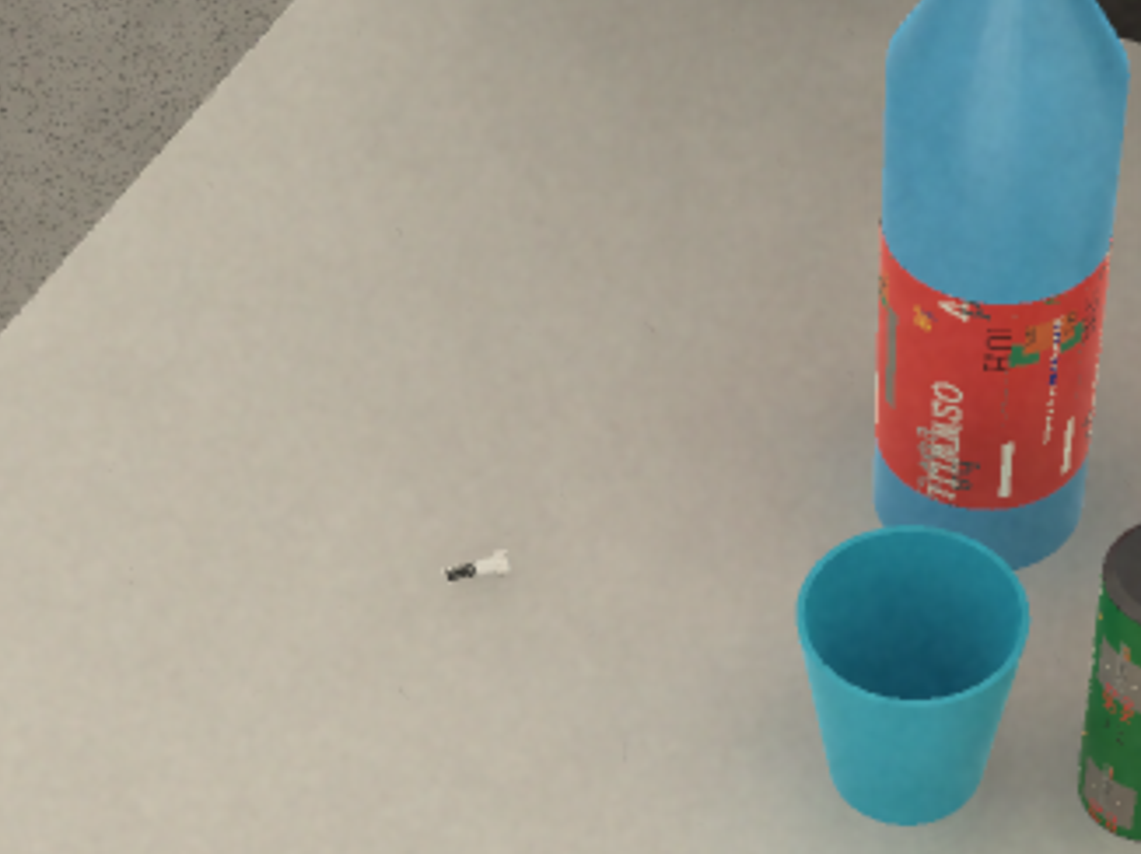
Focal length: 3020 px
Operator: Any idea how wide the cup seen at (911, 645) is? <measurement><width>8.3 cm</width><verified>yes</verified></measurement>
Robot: The cup seen at (911, 645) has a width of 8.3 cm.
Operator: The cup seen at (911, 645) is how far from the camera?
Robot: Seen from the camera, the cup seen at (911, 645) lies at a depth of 116.9 cm.
